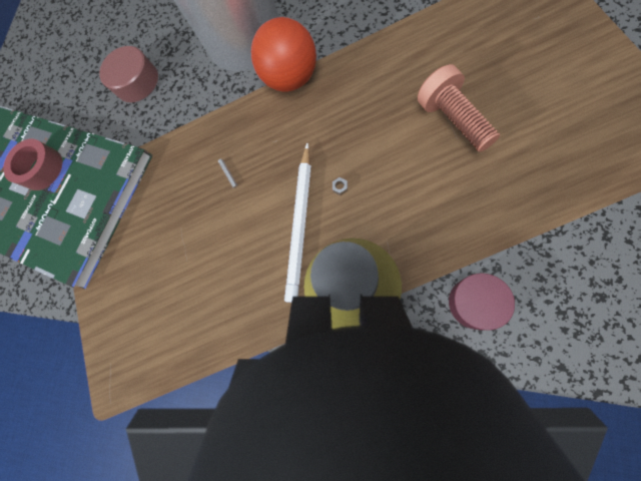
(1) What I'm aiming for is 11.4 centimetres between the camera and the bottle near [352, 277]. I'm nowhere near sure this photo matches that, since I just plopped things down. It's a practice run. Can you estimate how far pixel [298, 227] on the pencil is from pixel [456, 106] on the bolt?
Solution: 16.1 centimetres
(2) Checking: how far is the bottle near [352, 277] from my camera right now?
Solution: 14.5 centimetres
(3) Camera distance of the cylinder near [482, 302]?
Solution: 23.1 centimetres
